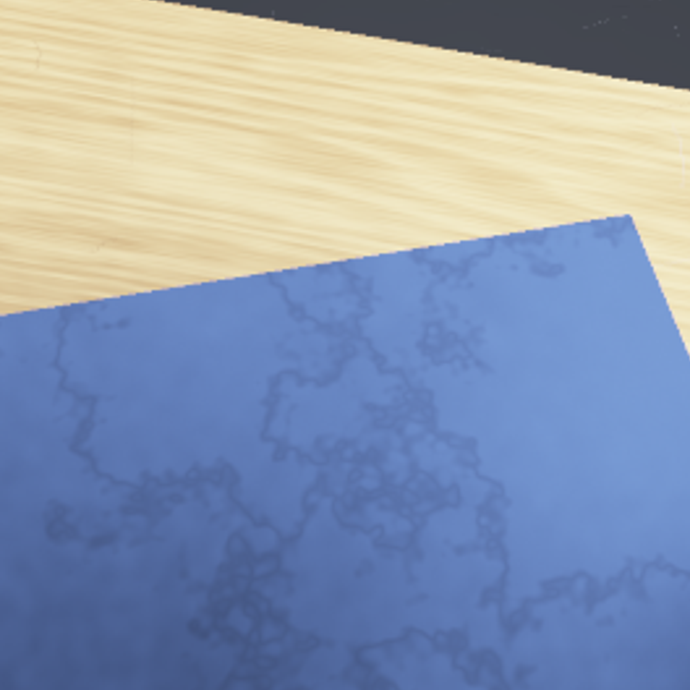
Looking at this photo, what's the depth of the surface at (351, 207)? Around 7.3 inches.
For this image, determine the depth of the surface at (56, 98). 7.7 inches, roughly.
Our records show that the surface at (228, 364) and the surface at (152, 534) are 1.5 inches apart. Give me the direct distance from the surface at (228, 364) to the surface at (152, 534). Straight line: 1.5 inches.
